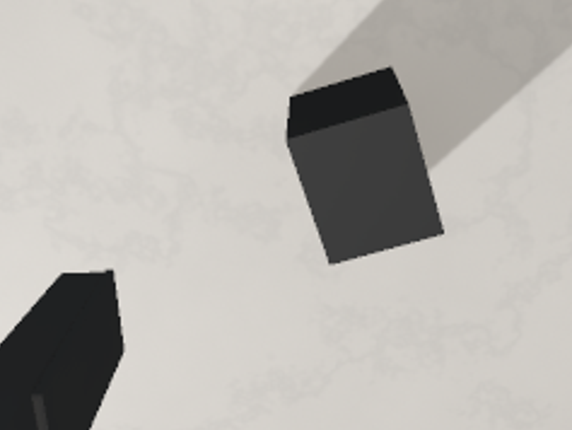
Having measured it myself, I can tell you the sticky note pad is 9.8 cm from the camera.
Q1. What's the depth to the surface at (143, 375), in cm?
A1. 20.3 cm

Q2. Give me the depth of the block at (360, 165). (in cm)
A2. 13.4 cm

